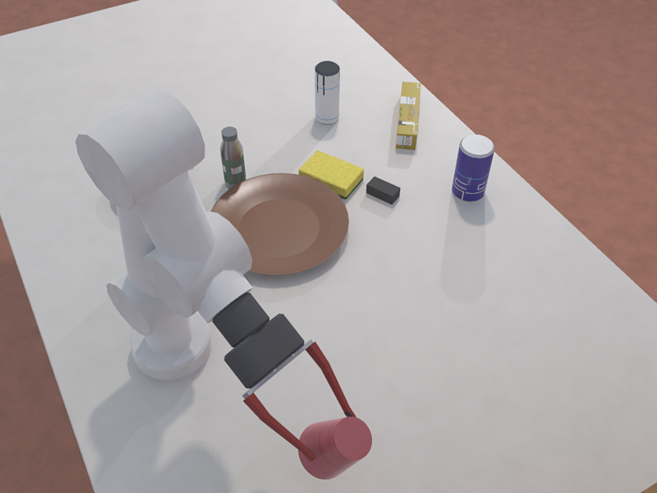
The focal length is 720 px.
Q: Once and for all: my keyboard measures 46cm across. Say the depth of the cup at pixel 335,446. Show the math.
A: Actual size ≈ 7.2 cm
Opposite edges: (318, 422), (349, 466)
Apparent size = √((349 - 318)² + (466 - 422)²) = 54 px
Distance = focal length × actual size / apparent size = 720 × 7.2 / 54 = 96.0 cm
